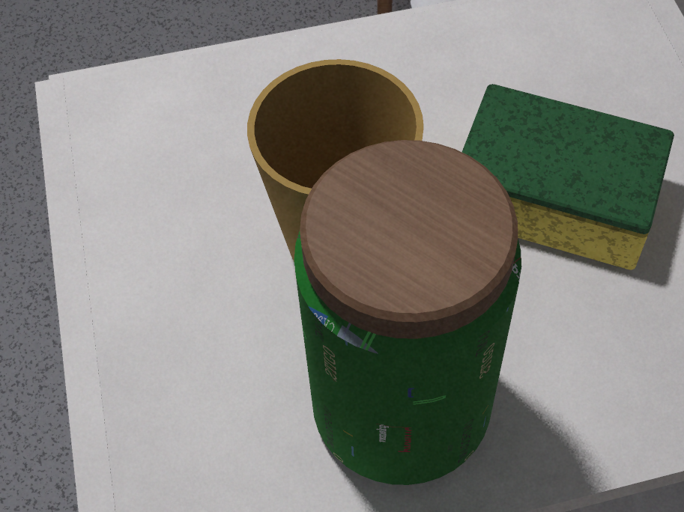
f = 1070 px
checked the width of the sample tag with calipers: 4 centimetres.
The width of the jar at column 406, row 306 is 7.3 centimetres.
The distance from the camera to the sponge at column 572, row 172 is 48.6 centimetres.
